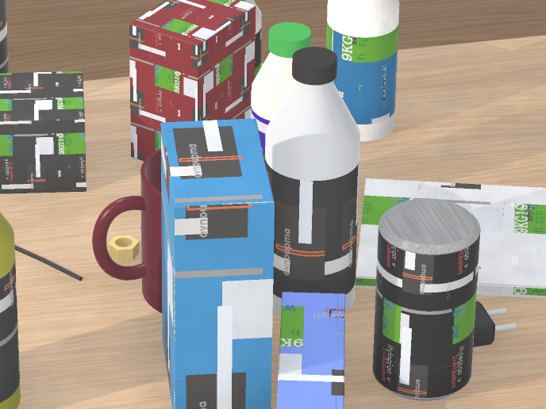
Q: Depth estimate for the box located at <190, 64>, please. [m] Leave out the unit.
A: 2.05
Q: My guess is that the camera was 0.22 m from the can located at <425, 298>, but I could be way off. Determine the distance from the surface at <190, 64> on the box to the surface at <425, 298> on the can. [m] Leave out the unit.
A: 0.33
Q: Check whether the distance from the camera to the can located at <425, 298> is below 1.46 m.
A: nope
